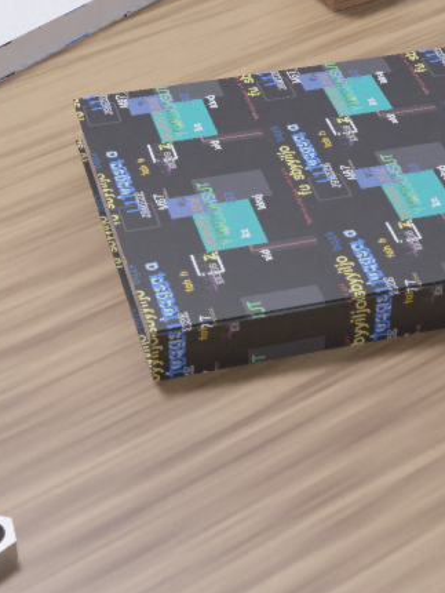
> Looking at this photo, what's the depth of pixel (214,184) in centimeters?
Approximately 47.6 cm
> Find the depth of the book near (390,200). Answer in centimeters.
Approximately 46.8 cm
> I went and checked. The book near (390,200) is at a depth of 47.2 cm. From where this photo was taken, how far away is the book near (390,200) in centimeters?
47.2 cm
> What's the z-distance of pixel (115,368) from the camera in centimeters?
Approximately 44 cm
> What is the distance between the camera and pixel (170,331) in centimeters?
Approximately 42.7 cm
